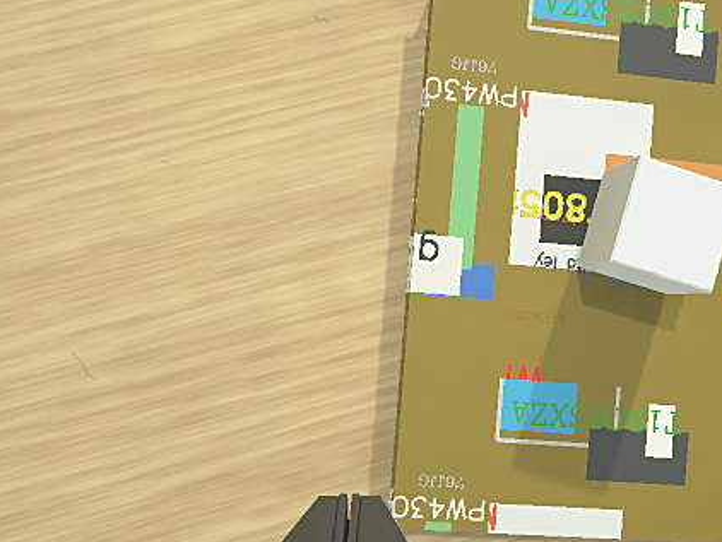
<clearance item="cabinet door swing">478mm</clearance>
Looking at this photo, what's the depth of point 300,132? 253mm.
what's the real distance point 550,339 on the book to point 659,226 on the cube 50mm.
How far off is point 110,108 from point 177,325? 69mm.
